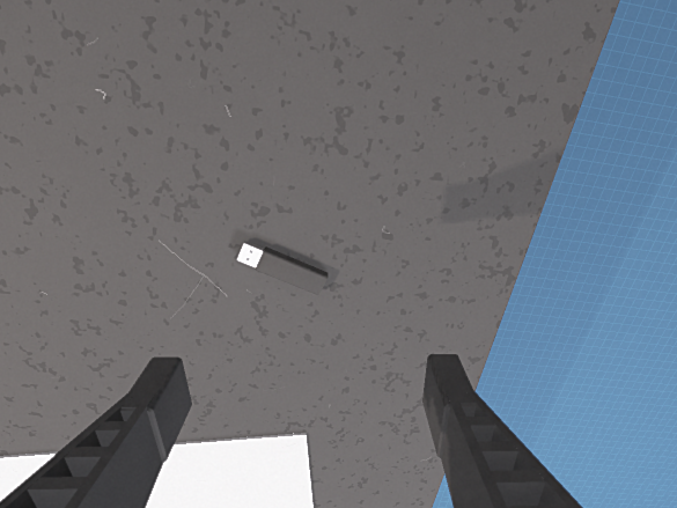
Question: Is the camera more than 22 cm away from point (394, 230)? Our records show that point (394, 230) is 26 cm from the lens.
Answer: yes

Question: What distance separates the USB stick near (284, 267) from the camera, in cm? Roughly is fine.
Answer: approximately 26 cm

